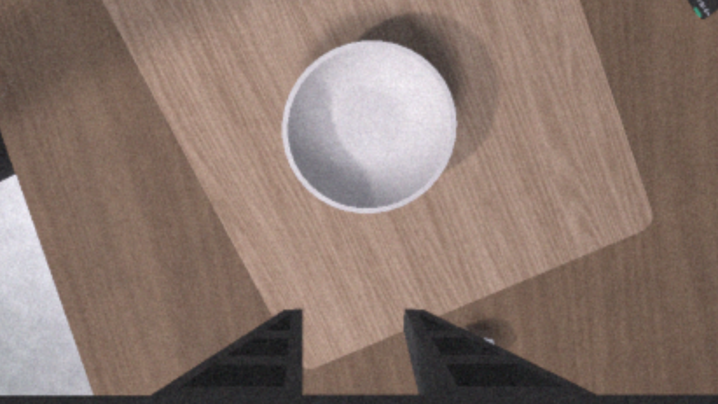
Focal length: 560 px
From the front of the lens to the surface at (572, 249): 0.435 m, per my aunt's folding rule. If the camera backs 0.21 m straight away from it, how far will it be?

0.645 m

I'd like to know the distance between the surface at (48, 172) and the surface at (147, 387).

0.186 m

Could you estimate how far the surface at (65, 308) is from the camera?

0.413 m

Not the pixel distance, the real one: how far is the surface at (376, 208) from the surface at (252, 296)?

0.124 m

